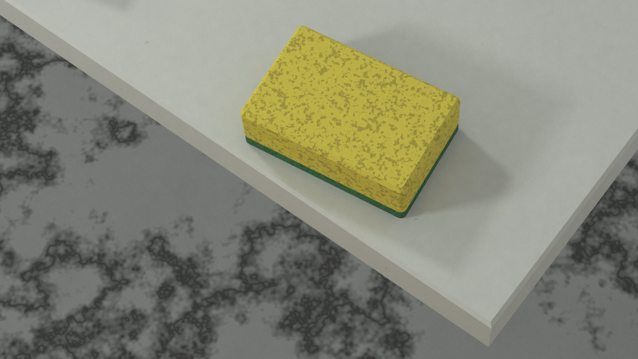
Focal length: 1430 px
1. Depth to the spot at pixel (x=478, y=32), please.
789 mm
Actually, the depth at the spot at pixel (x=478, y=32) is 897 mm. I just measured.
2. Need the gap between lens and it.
897 mm
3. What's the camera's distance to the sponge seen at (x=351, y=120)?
831 mm
